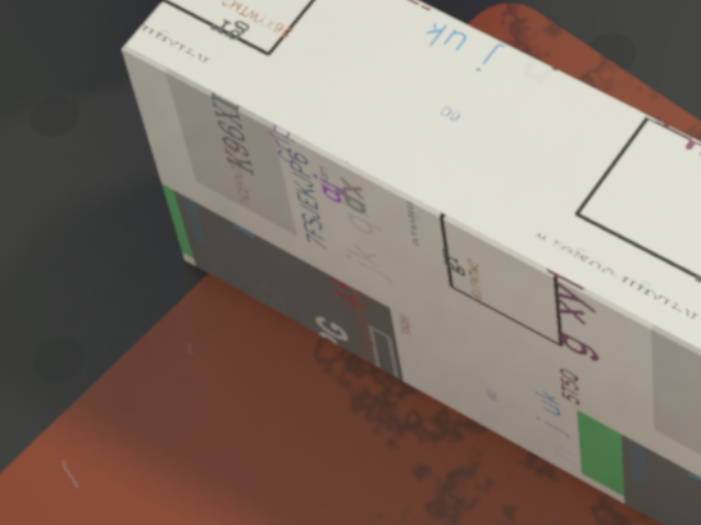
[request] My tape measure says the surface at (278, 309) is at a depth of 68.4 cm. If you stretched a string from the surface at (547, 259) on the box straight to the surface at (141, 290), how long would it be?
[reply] ~14.6 cm
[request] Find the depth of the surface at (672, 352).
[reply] ~57.3 cm
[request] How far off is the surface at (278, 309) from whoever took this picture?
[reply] 68.4 cm
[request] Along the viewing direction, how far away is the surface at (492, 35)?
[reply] ~72.2 cm
